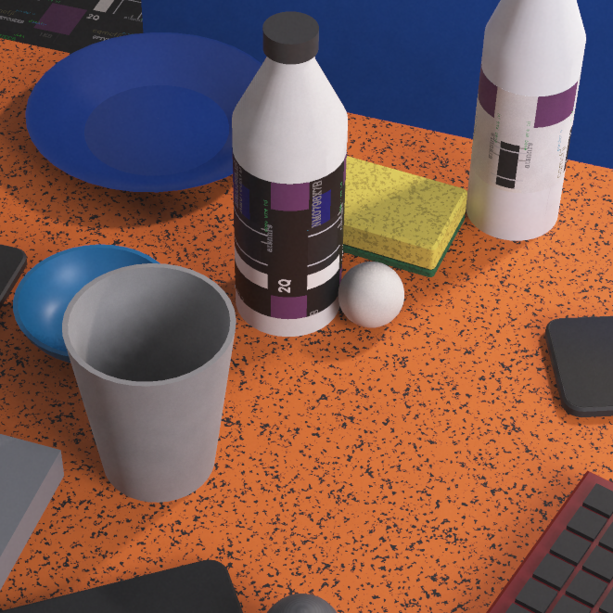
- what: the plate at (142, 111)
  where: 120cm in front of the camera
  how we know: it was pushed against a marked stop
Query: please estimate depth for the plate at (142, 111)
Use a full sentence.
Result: Seen from the camera, the plate at (142, 111) lies at a depth of 120cm.
